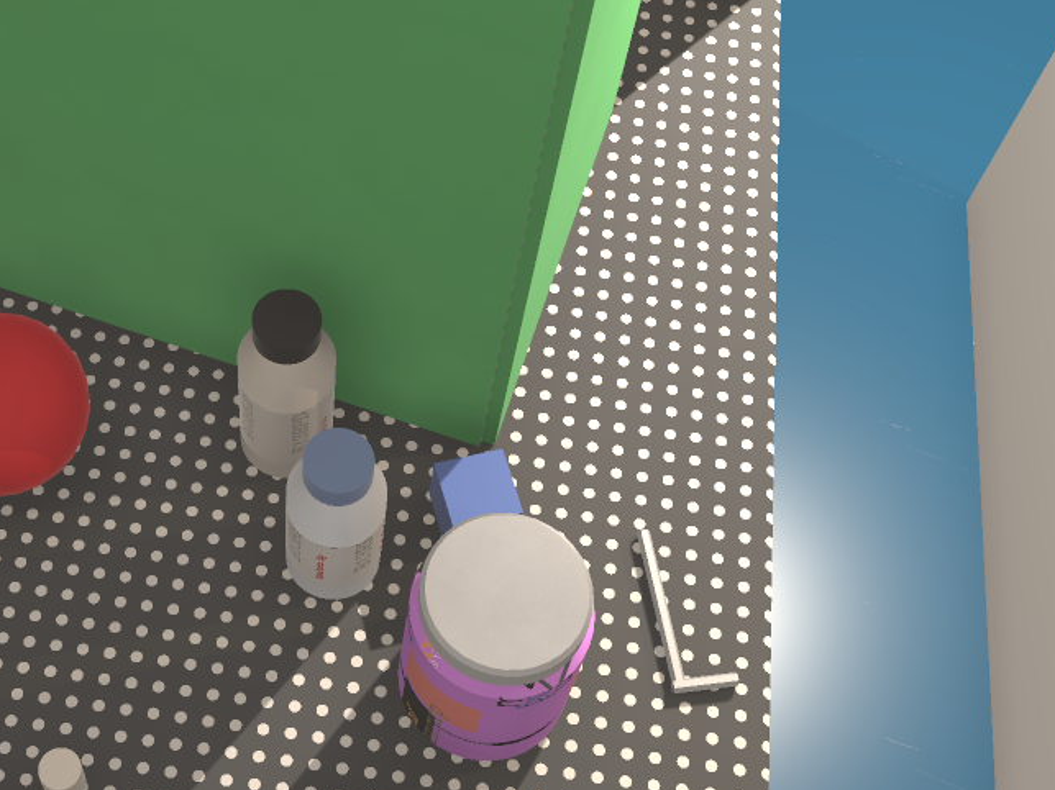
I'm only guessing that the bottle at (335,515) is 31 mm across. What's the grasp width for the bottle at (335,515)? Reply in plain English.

I'd estimate 42 mm.

